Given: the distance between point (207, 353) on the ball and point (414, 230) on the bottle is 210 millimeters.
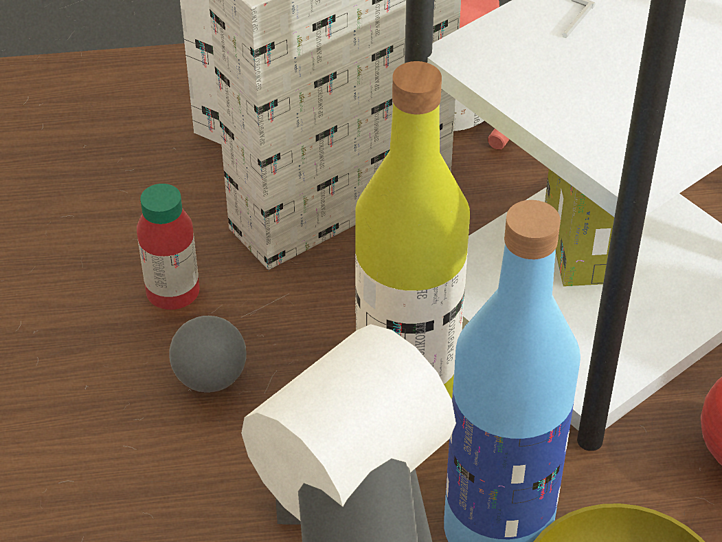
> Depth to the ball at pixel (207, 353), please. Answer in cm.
Depth: 111.6 cm.
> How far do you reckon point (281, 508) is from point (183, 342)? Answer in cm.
I get 14.7 cm.
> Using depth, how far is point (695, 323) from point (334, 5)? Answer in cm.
It comes to 36.6 cm.
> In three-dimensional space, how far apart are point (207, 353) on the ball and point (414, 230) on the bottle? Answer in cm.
It comes to 21 cm.
